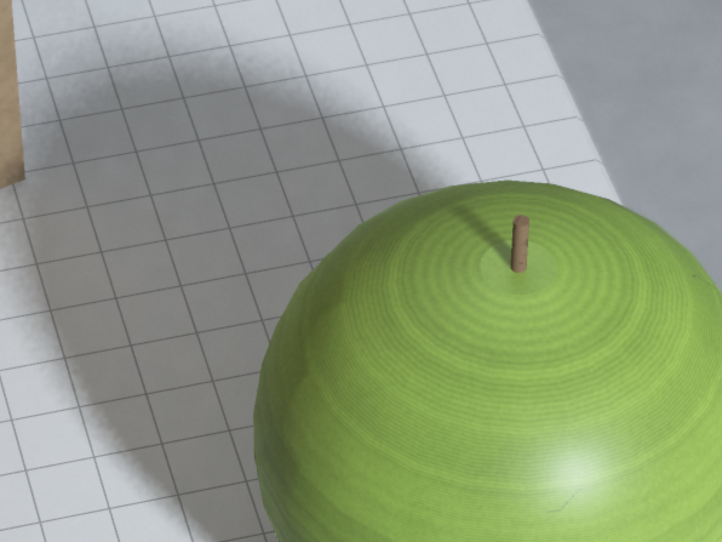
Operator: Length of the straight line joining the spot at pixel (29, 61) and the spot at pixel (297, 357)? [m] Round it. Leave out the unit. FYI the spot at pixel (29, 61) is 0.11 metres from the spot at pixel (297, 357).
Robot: 0.11
